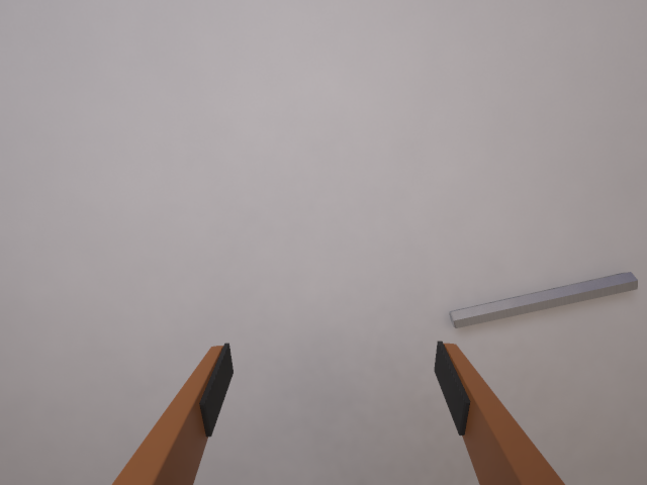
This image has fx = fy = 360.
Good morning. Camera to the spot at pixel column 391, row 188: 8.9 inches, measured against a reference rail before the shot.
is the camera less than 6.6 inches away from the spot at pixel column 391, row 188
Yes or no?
No
